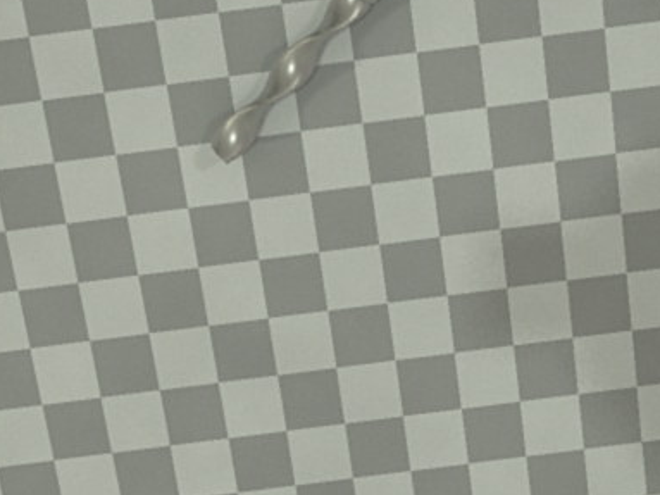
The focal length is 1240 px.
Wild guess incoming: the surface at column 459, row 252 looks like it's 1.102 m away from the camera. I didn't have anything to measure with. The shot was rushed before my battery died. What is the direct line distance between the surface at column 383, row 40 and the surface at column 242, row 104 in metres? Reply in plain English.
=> Measured in 3D, the distance from the surface at column 383, row 40 to the surface at column 242, row 104 is 0.039 m.
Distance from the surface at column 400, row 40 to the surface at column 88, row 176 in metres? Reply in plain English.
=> The 3D distance between the surface at column 88, row 176 and the surface at column 400, row 40 comes to 0.086 m.
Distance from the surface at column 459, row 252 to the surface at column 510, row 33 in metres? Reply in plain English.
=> From the surface at column 510, row 33 to the surface at column 459, row 252 it is 0.057 m.
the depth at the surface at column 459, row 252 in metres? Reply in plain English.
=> The camera sees the surface at column 459, row 252 at a depth of 0.317 m.
